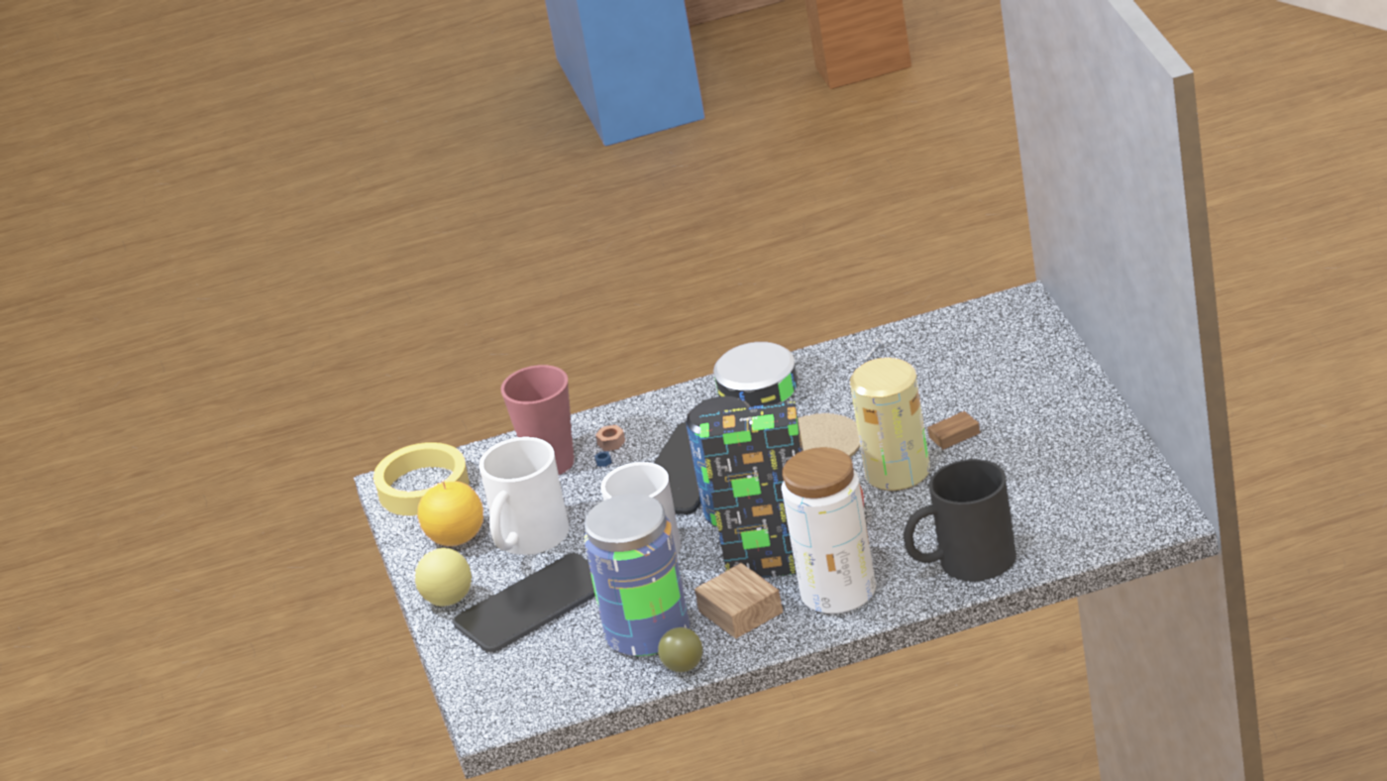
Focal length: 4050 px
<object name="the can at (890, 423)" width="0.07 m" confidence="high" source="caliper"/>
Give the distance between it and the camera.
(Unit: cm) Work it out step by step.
Physical span ≈ 7.0 cm (from the question)
Edges: (858, 429), (923, 419)
Span in pixels = sqrt((923 - 858)^2 + (429 - 419)^2) = 66 px
Distance from the camera = focal length * physical span / span in pixels = 4050 * 7.0 / 66 = 429.5 cm
